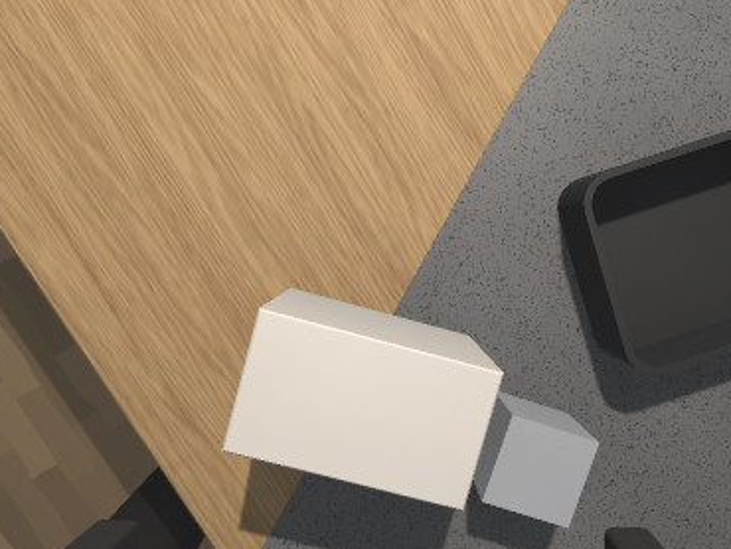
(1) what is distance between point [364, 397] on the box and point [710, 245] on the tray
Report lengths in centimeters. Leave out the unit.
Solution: 18.6
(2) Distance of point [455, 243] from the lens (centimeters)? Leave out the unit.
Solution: 26.6
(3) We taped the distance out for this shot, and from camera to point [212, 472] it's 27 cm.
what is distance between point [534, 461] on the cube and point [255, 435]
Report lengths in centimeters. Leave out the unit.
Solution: 11.3
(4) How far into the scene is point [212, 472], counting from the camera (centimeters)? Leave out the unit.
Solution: 27
